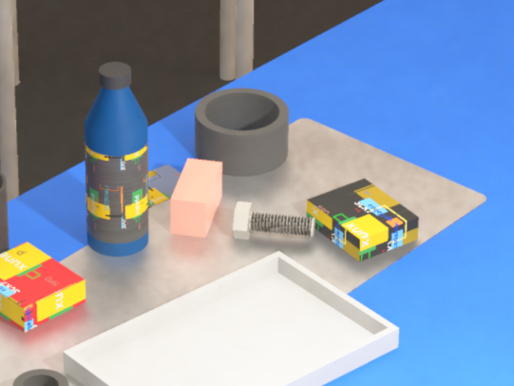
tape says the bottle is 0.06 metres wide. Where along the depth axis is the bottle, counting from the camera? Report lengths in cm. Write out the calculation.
Actual span = 6.0 cm (as stated)
Edges: (86, 159), (147, 158)
Apparent span = sqrt((147 - 86)^2 + (159 - 158)^2) = 61 px
Focal length: about 2710 px
Depth = focal length * actual span / apparent span = 2710 * 6.0 / 61 = 266.6 cm
